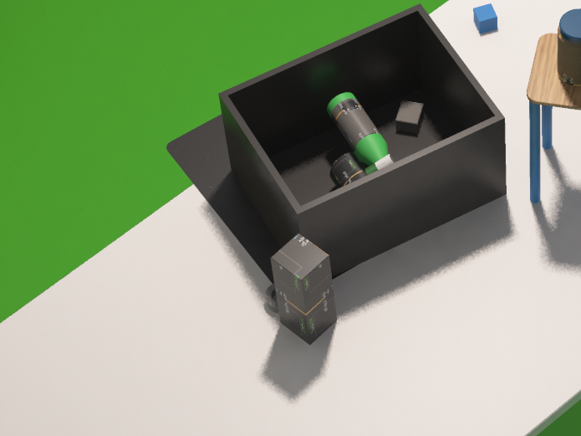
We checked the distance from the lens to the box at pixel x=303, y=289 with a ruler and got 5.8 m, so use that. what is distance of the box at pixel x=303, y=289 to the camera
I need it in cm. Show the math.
Depth ≈ 580.0 cm (from the question)
So the depth is 580.0 cm.
